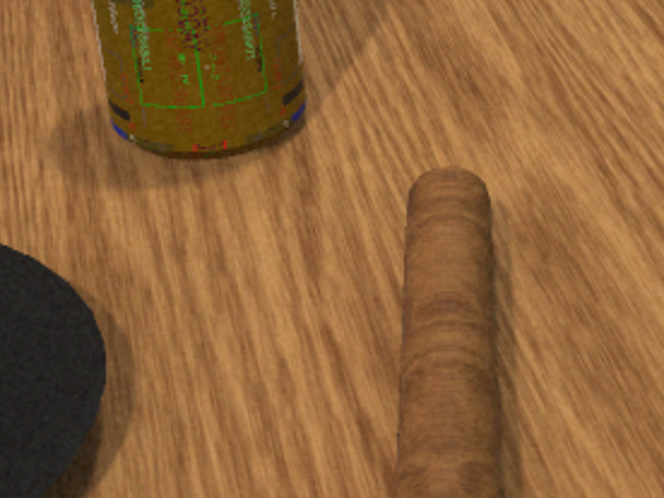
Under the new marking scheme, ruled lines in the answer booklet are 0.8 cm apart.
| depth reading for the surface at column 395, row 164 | 65.1 cm |
